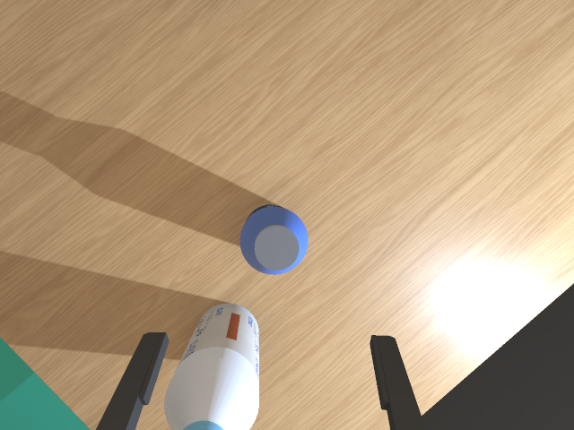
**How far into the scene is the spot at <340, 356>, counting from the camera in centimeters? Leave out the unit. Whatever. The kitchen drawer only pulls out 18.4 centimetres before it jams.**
38.4

